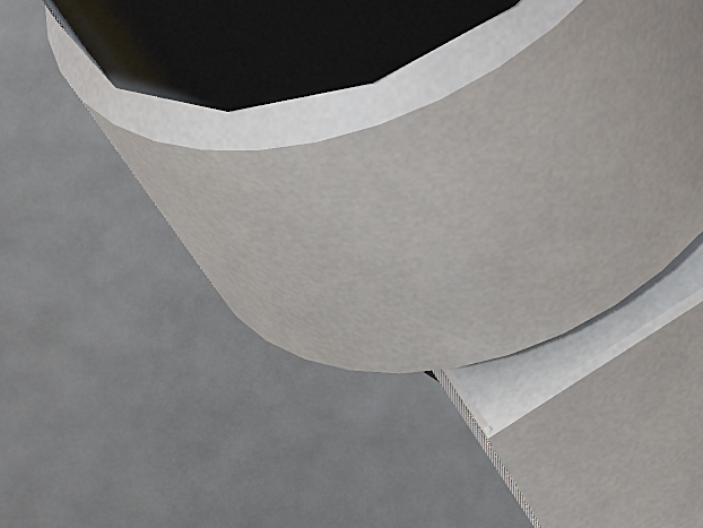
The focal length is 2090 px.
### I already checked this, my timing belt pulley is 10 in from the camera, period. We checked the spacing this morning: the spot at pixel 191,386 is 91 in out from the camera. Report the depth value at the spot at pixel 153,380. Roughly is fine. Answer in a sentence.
The camera is 91 in from the spot at pixel 153,380.

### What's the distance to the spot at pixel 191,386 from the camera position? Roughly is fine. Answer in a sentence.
You said it's 91 in.

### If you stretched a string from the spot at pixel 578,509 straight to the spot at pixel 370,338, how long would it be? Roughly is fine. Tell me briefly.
1 in

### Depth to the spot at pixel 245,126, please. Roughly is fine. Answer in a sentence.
The camera is 6 in from the spot at pixel 245,126.

